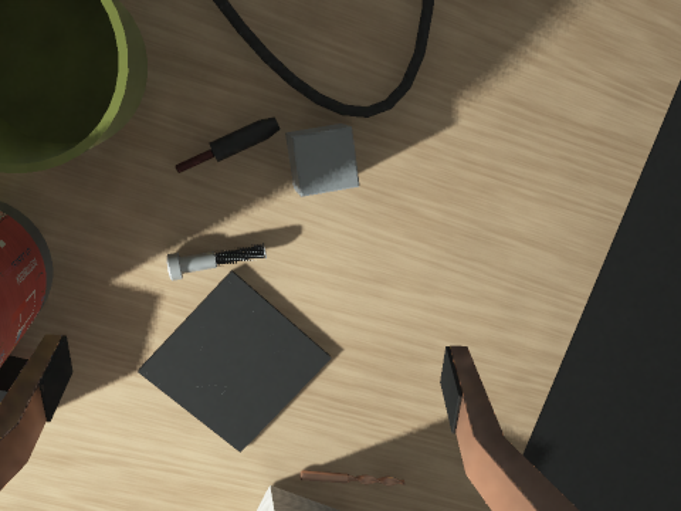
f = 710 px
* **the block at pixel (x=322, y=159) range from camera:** 30 centimetres
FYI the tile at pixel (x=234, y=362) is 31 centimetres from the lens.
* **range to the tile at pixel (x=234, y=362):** 31 centimetres
